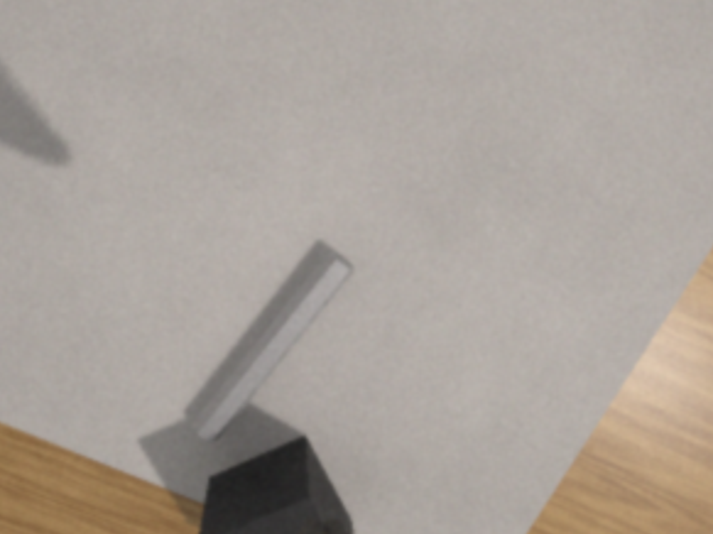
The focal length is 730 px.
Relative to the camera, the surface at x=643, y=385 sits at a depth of 22.8 cm.
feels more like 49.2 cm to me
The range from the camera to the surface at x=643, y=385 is 22.8 cm.
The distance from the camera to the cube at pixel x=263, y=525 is 18.9 cm.
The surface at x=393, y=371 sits 21.7 cm from the camera.
